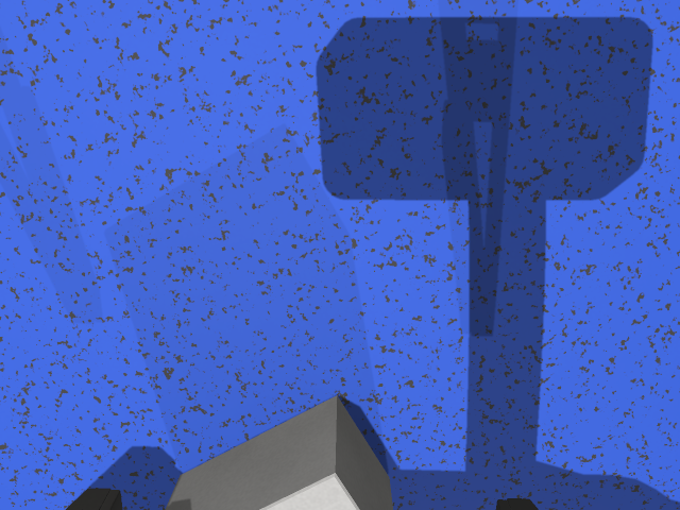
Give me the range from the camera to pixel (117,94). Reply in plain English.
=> Pixel (117,94) sits about 11.7 cm away.
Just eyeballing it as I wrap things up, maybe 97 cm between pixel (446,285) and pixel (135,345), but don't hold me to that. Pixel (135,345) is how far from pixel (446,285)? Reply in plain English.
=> Estimated: 7.3 cm.
